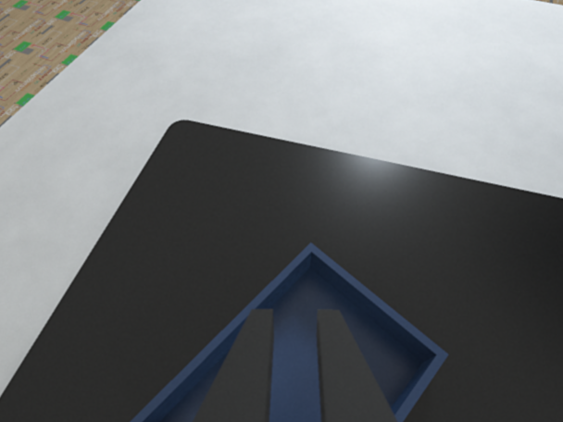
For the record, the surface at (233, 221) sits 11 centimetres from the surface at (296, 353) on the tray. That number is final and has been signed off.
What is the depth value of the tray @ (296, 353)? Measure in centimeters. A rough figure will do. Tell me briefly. It's 23 centimetres away.
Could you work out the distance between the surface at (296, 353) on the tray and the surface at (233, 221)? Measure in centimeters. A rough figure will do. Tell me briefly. 11 centimetres
